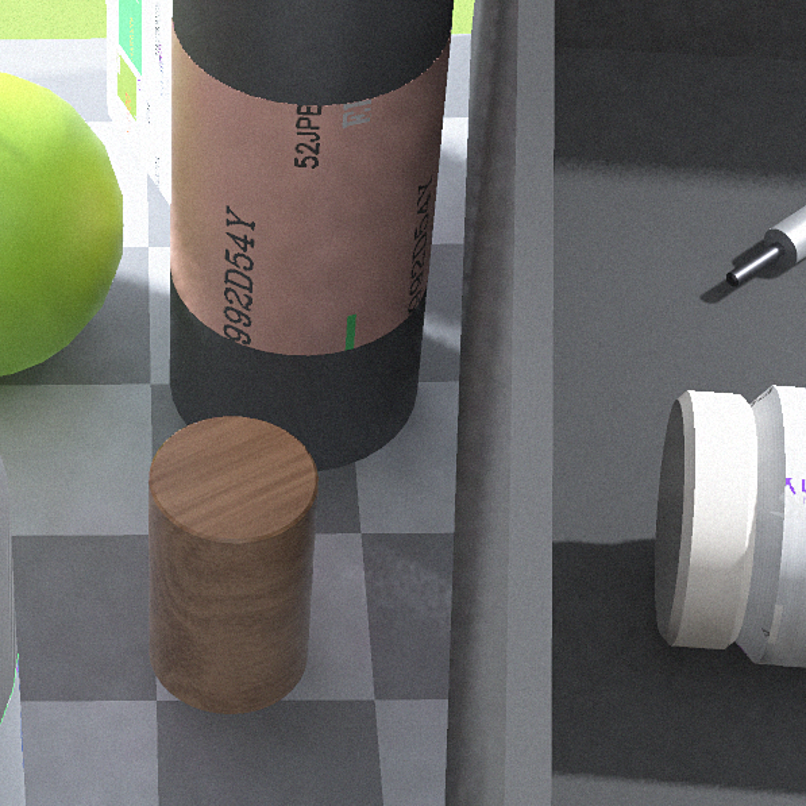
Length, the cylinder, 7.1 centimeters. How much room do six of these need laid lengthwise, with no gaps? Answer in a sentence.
It works out to 42.6 centimeters.
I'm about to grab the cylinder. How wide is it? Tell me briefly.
3.6 centimeters
